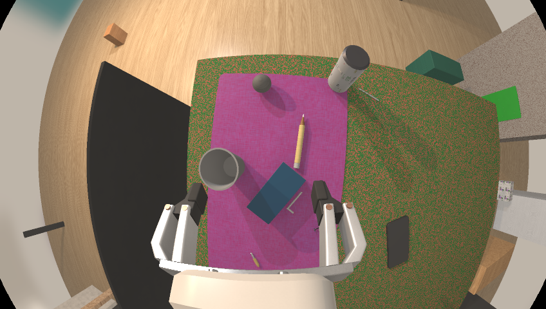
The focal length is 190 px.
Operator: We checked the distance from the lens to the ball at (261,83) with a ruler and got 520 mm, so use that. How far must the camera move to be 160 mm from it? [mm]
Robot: 360
